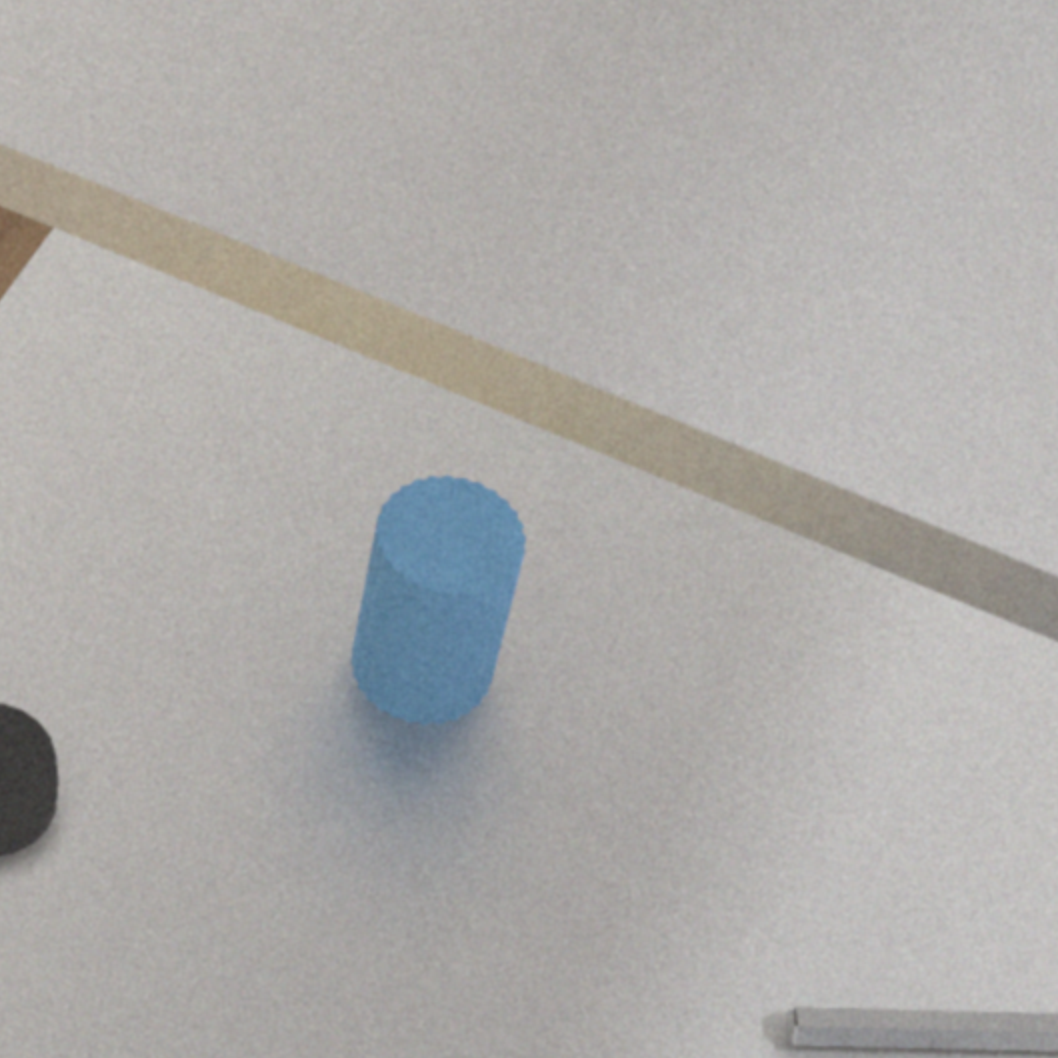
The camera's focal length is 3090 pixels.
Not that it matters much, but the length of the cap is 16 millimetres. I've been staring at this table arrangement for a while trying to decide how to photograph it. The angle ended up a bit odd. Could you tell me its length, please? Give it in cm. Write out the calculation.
True size = 1.6 cm, as given
There's nothing to calculate: the length is 1.6 cm.
